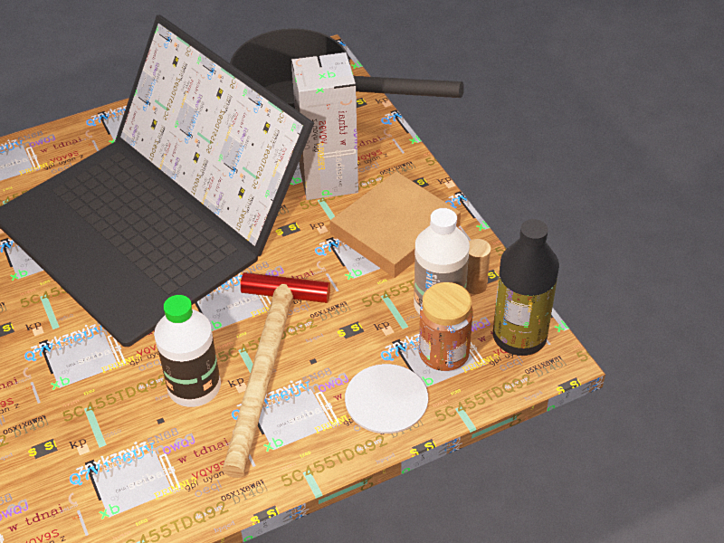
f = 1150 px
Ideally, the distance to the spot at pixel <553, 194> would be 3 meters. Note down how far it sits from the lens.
~2.89 meters
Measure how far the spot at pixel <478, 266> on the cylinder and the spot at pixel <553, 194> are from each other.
~1.53 meters
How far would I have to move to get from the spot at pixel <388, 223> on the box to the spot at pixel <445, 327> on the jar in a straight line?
~0.24 meters
